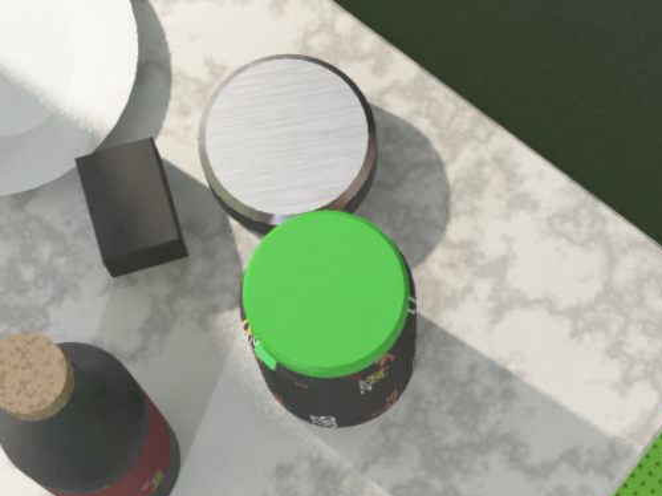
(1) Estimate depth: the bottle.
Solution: approx. 78.3 cm
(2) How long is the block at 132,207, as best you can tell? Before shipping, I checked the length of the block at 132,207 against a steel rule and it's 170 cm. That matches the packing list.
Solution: About 5.9 cm, going by the photo. Is 170 cm a typo?
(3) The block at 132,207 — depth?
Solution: approx. 94.7 cm
